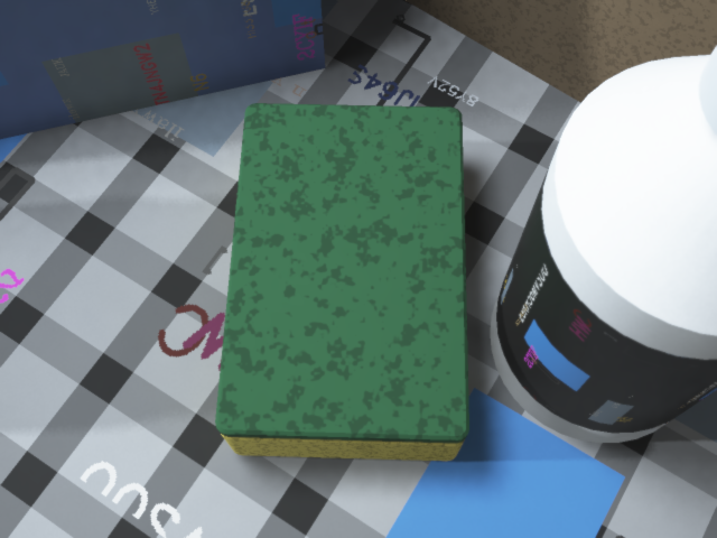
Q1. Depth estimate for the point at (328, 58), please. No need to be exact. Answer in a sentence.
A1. The point at (328, 58) is at a depth of 13 inches.

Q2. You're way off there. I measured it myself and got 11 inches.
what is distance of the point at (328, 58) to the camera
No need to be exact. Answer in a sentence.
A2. Measured from the camera, the point at (328, 58) is 11 inches away.

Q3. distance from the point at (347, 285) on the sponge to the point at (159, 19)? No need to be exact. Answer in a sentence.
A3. Measured in 3D, the distance from the point at (347, 285) on the sponge to the point at (159, 19) is 4 inches.

